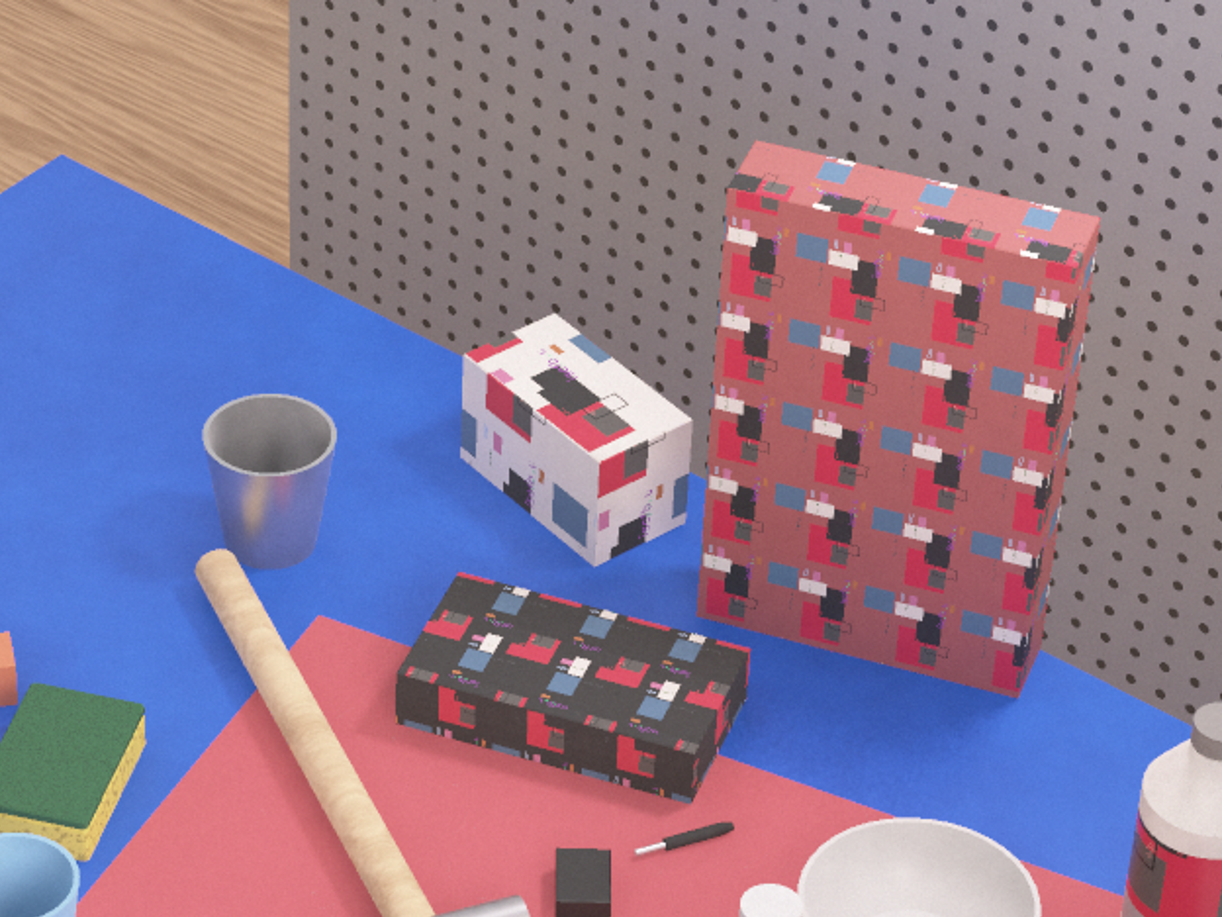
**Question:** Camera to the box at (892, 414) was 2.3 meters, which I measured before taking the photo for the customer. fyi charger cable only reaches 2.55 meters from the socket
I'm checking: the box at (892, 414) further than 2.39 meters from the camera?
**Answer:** No

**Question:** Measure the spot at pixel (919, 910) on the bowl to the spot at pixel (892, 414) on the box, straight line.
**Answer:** Around 0.25 meters

